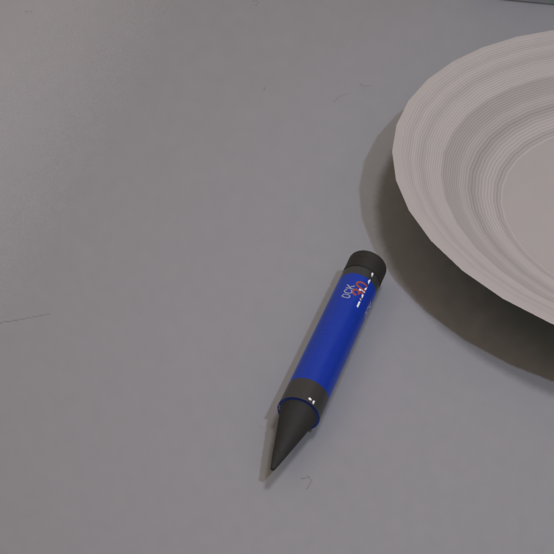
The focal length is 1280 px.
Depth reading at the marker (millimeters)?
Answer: 413 millimeters
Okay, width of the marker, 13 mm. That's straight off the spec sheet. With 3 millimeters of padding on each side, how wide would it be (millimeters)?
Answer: 19 millimeters
